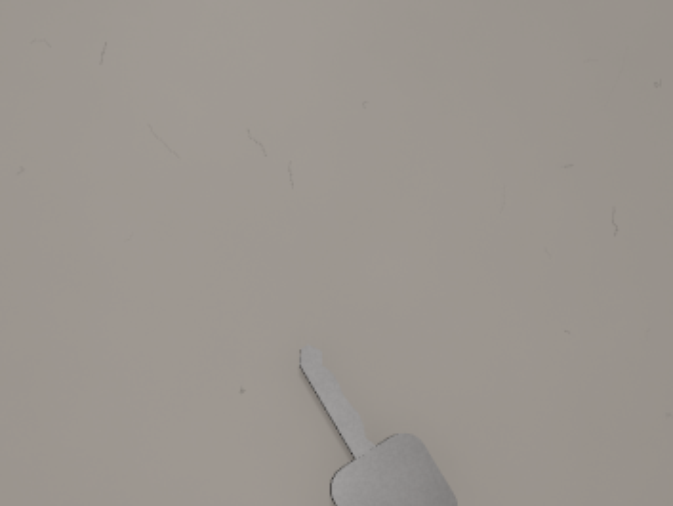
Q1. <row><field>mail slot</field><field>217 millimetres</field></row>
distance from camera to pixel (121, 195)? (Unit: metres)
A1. about 0.177 metres

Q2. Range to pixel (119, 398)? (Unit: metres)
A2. about 0.164 metres

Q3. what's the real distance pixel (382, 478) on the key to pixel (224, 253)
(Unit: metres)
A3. about 0.064 metres

